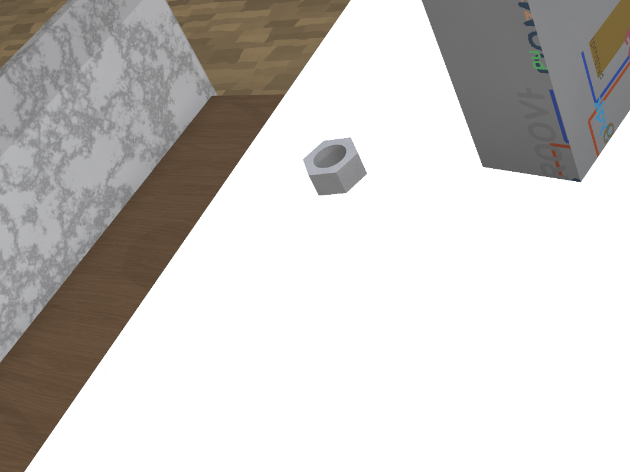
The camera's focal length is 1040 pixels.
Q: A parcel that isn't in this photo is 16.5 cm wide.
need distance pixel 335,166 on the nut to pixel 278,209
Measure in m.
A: 0.028
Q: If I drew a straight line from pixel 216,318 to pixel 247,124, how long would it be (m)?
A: 1.234
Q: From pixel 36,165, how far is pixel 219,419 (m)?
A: 1.143
